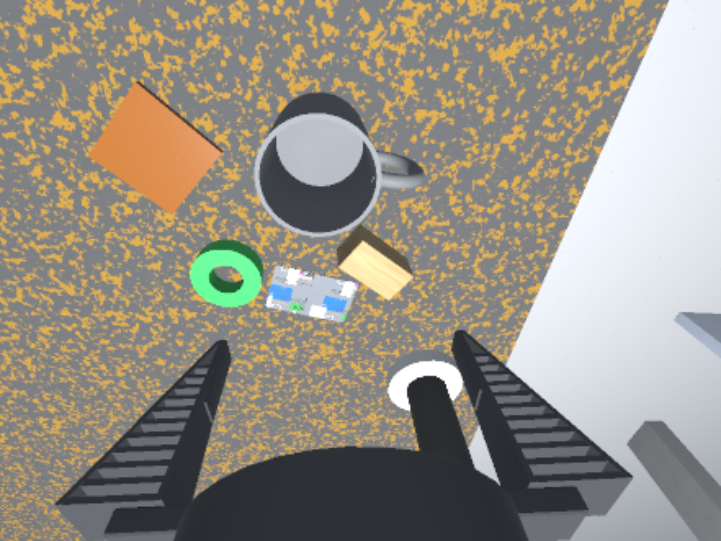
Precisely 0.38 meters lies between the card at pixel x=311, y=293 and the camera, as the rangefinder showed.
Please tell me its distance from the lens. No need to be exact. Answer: 0.38 meters.
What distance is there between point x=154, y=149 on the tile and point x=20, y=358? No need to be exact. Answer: 0.31 meters.
